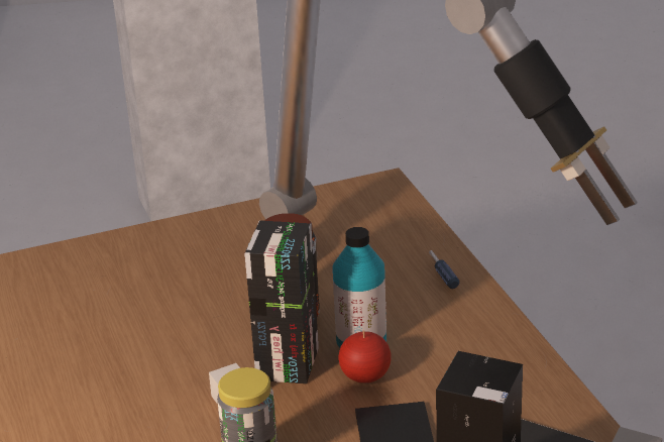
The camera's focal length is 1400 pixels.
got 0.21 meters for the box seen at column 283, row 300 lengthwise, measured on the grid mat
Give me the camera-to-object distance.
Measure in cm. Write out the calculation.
Real span ≈ 21.0 cm (from the question)
Opposite edges: (277, 221), (286, 381)
Span in the image = √((286 − 277)² + (381 − 221)²) = 160 px
Depth = focal length × real span / span in the image = 1400 × 21.0 / 160 = 183.8 cm
